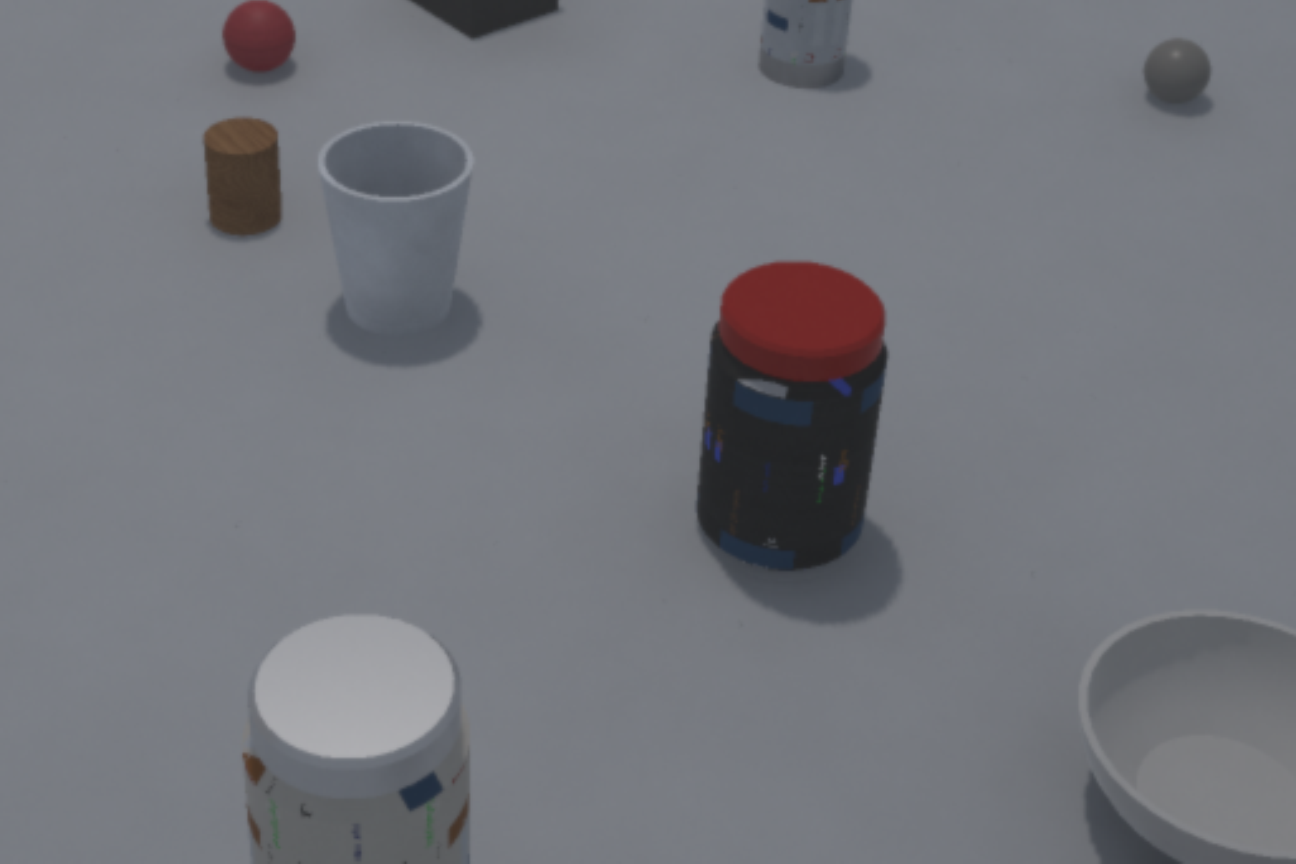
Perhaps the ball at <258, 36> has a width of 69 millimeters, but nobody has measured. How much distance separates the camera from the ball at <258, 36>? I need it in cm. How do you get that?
Actual span: about 3.8 cm
Edges: (234, 10), (284, 60)
Span in the image = sqrt((284 - 234)^2 + (60 - 10)^2) = 71 px
Focal length: about 2050 px
Distance from the camera = focal length * actual span / span in the image = 2050 * 3.8 / 71 = 109.7 cm
